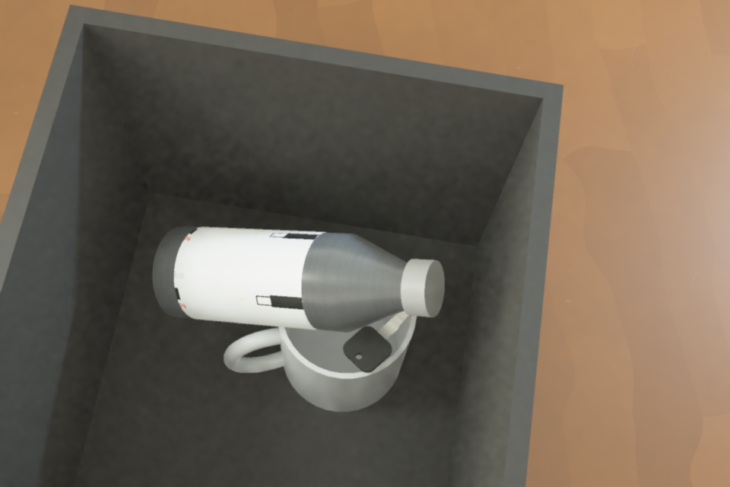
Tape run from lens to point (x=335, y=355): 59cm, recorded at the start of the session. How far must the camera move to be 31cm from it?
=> 28cm
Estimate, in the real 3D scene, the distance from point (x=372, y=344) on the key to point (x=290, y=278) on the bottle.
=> 6.8cm
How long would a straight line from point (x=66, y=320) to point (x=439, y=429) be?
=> 22.8cm
